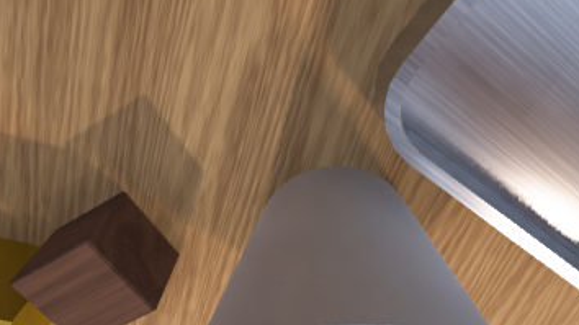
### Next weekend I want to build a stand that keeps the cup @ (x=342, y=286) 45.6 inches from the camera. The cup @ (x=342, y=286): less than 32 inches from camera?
yes

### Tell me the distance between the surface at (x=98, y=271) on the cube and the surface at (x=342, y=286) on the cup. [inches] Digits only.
3.9

